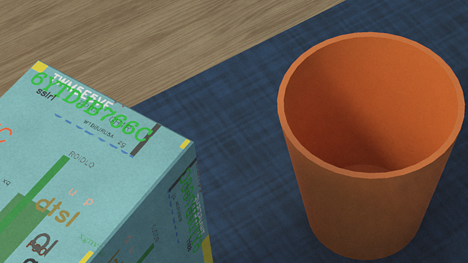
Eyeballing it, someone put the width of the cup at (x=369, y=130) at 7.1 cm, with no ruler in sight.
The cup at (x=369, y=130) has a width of 8.2 cm.
